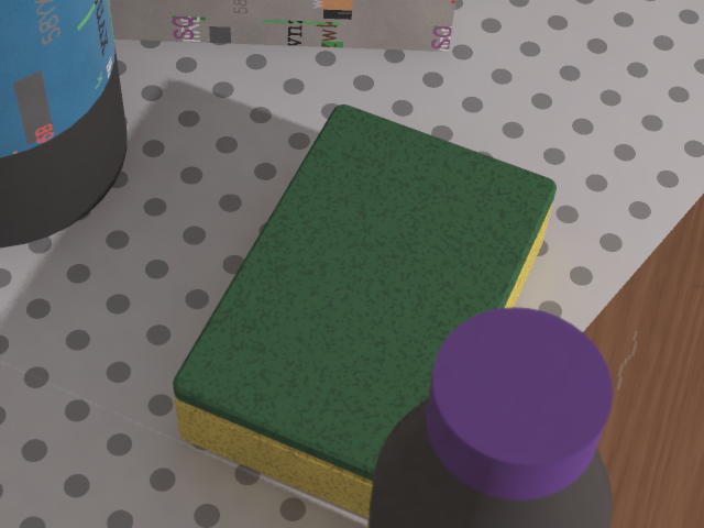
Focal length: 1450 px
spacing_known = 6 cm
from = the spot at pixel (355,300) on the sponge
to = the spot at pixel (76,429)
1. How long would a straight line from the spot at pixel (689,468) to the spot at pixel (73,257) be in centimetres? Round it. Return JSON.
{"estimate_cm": 13}
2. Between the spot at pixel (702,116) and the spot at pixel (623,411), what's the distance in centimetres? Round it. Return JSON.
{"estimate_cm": 8}
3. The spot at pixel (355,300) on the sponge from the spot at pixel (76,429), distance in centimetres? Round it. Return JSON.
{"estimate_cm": 6}
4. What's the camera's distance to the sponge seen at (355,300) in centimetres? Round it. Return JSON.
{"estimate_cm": 28}
